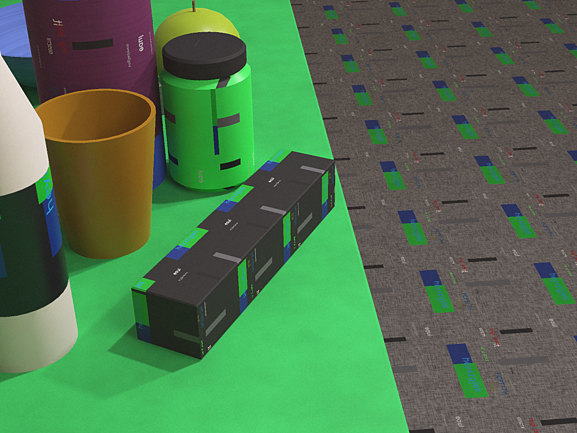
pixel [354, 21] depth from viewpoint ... 345.7 cm.
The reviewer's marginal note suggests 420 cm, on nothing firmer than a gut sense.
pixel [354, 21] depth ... 345.7 cm.
